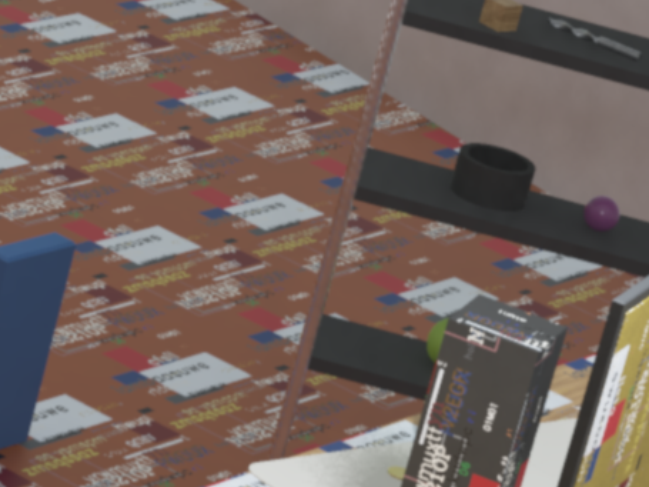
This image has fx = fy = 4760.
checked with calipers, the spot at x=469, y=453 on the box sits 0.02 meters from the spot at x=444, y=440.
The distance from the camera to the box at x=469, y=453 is 3.26 meters.
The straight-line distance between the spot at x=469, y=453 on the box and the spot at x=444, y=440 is 0.02 meters.
